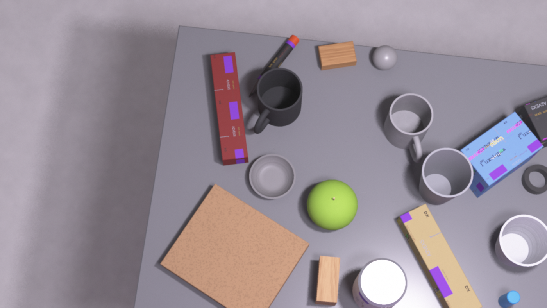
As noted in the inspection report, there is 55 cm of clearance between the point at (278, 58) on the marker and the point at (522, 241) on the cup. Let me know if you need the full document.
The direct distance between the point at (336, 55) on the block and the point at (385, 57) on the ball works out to 9 cm.
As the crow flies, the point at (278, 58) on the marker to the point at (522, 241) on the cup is 55 cm.
